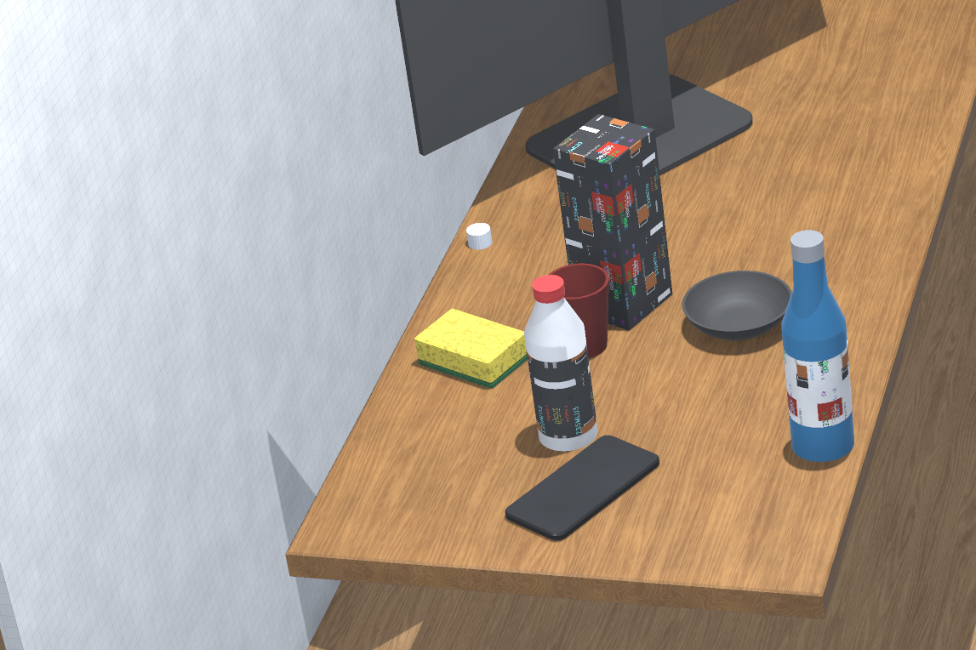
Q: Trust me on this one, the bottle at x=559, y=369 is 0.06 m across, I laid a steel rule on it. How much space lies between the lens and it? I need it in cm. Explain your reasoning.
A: Physical span = 6.0 cm (your figure)
Edges: (528, 366), (588, 358)
Apparent span = √((588 − 528)² + (366 − 358)²) = 61 px
Focal length ≈ 3070 px
Depth = focal length × physical span / apparent span = 3070 × 6.0 / 61 = 302.0 cm
